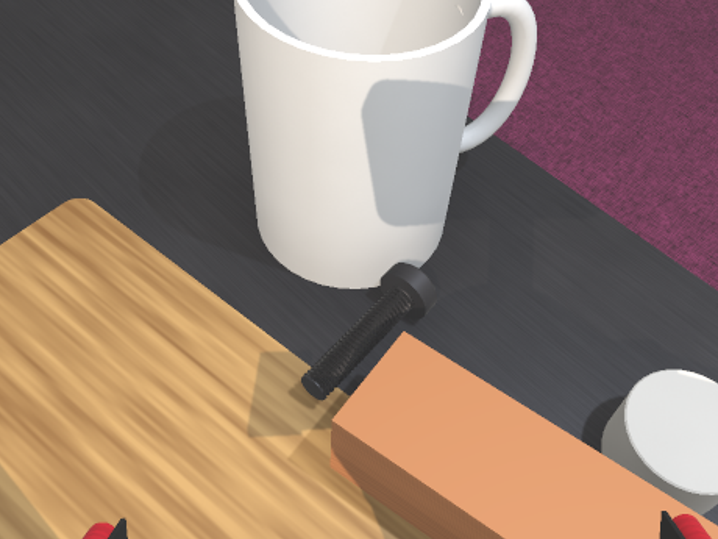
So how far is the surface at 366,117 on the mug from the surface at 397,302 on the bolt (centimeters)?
8 cm
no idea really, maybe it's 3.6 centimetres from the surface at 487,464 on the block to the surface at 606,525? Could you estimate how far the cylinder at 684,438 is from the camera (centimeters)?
24.1 cm
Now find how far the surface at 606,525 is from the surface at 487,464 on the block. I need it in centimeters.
3.8 cm
